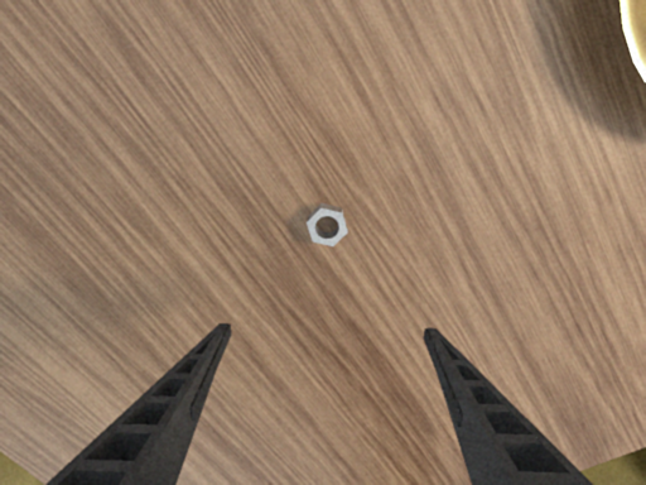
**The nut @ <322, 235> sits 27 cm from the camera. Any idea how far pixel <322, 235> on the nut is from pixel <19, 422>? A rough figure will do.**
Roughly 36 cm.

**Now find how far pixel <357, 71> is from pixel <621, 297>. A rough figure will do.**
Roughly 27 cm.

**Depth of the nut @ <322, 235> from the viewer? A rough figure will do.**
27 cm.

